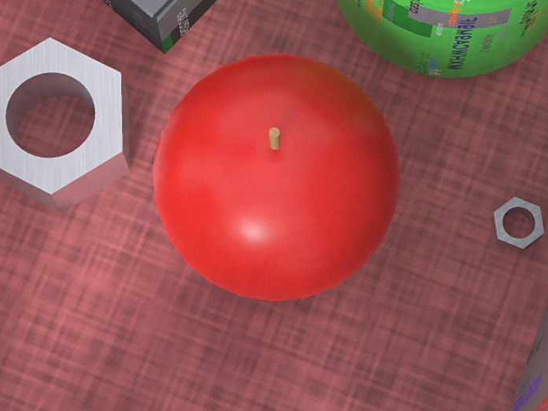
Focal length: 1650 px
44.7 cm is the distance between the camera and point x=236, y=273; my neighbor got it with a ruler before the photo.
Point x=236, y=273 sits 44.7 cm from the camera.
